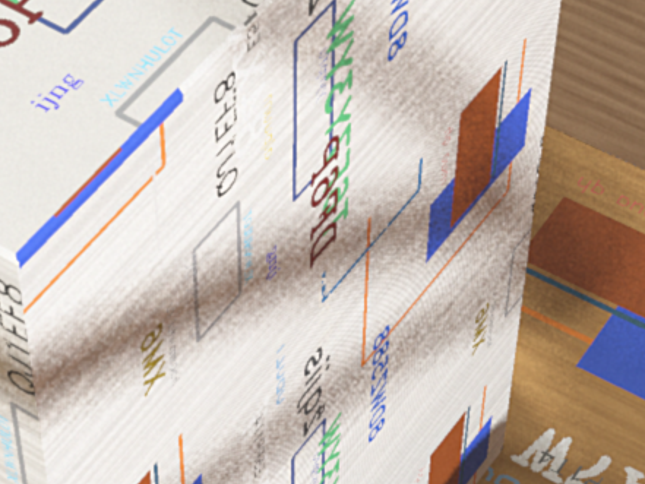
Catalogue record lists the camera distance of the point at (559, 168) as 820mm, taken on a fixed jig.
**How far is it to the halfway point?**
That comes to 410mm.

